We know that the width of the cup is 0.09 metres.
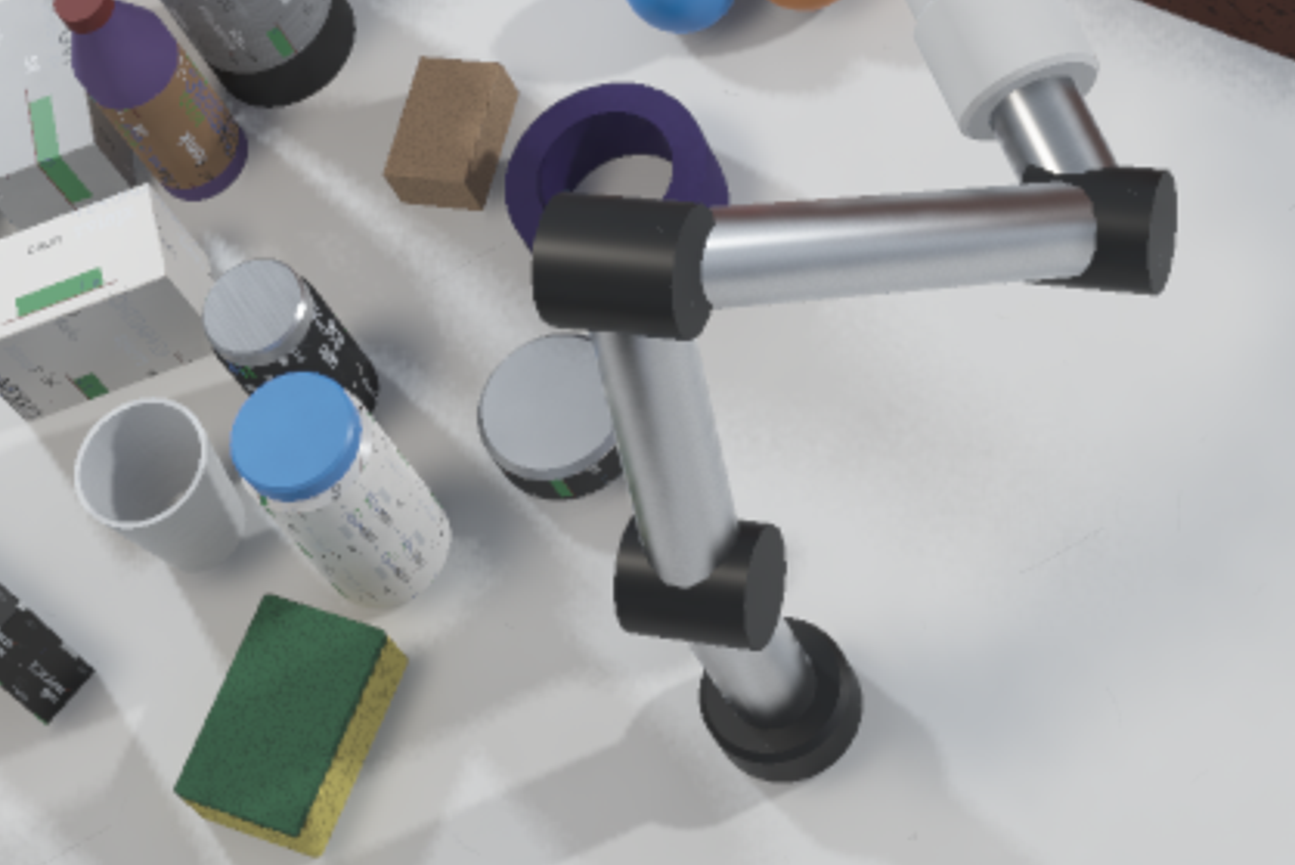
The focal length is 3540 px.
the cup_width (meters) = 0.09
